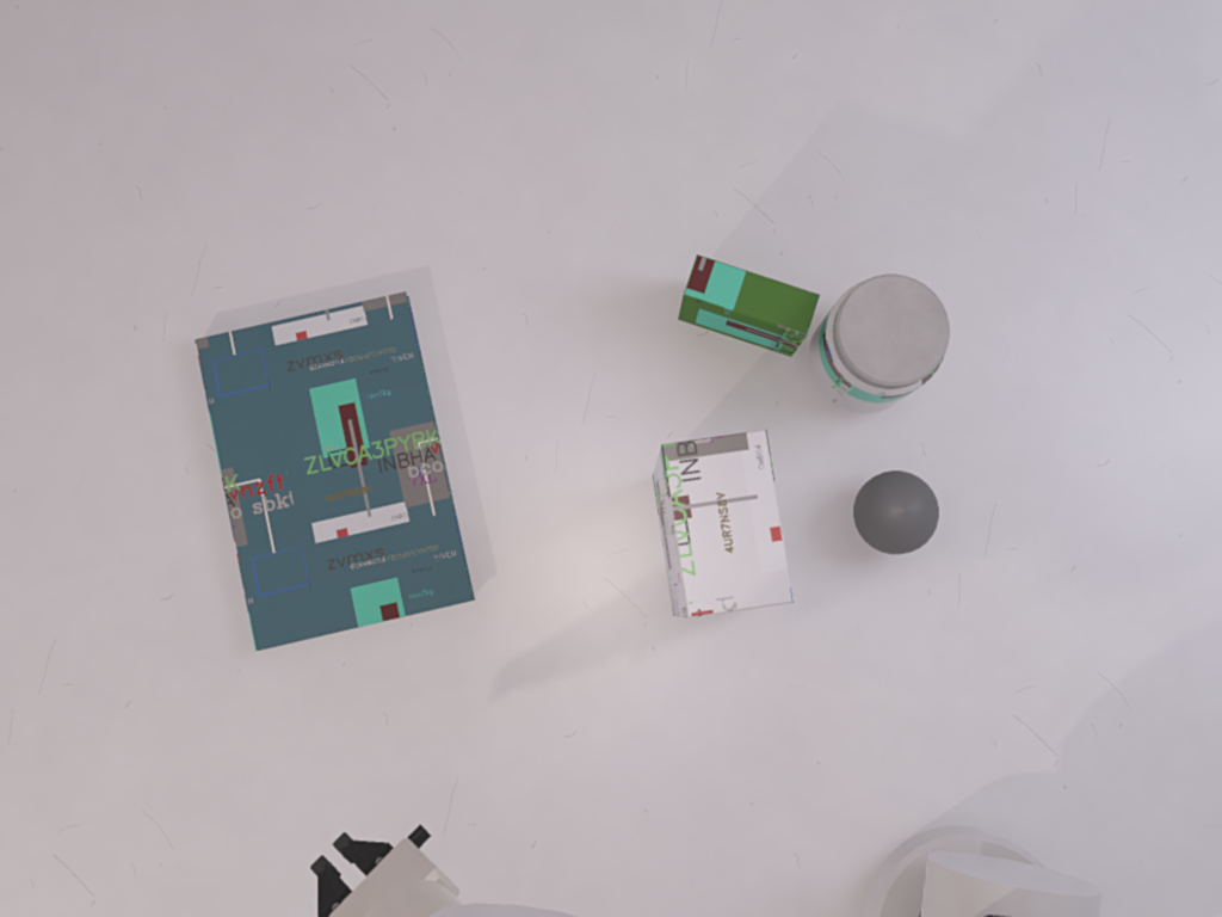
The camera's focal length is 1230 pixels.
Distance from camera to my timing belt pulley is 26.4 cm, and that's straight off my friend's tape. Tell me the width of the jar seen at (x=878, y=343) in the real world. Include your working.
Depth ~ 77.3 cm
Endpoints: (836, 302), (921, 386)
Apparent span = sqrt((921 - 836)**2 + (386 - 302)**2) = 120 px
Real span = depth * apparent span / focal length = 77.3 * 120 / 1230 = 7.5 cm
